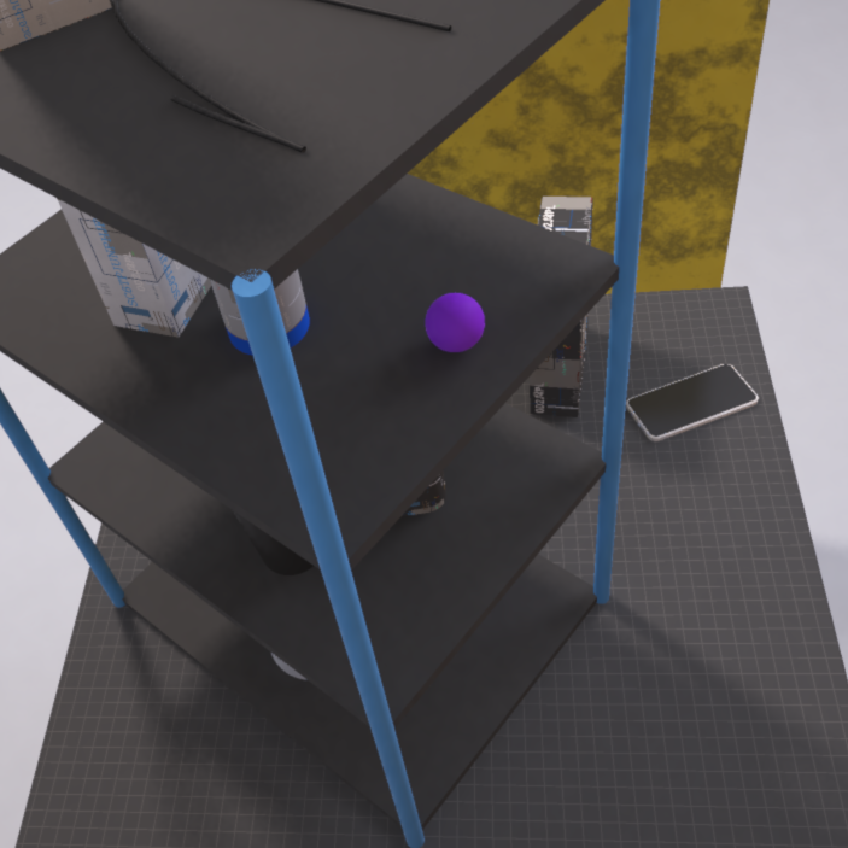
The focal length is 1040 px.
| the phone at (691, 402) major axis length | 14.1 cm |
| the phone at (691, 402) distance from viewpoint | 123.4 cm |
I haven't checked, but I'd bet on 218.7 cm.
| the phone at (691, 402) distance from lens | 123.4 cm |
